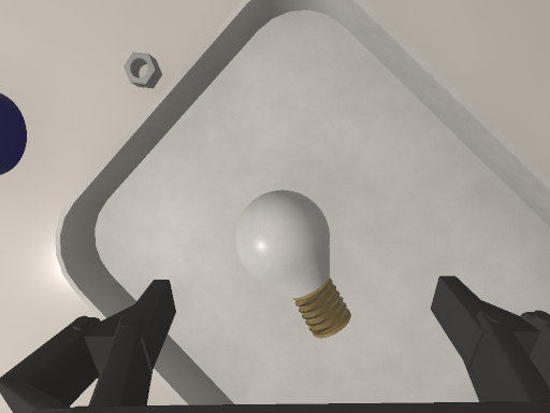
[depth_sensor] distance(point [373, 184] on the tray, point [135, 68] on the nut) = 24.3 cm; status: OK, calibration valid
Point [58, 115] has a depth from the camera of 30.4 cm.
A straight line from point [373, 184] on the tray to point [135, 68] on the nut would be 24.3 cm long.
